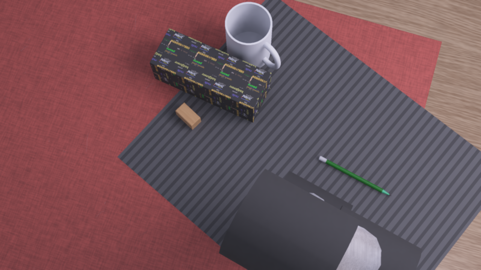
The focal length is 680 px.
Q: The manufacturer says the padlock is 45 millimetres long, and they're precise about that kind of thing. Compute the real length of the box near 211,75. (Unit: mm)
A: 201 millimetres.
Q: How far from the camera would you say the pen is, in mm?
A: 1154 millimetres.
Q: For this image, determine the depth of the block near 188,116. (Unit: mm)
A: 1171 millimetres.
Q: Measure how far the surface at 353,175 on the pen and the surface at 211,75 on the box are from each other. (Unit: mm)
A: 294 millimetres.
